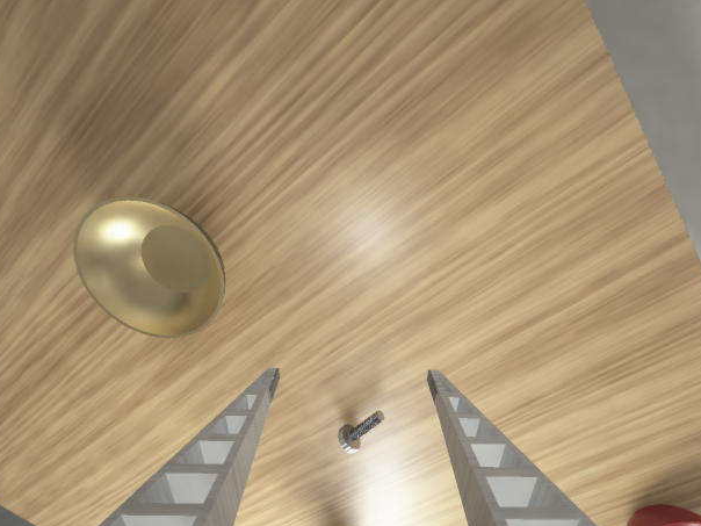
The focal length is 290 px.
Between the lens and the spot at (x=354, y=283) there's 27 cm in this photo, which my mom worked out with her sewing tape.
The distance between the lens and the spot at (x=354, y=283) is 27 cm.
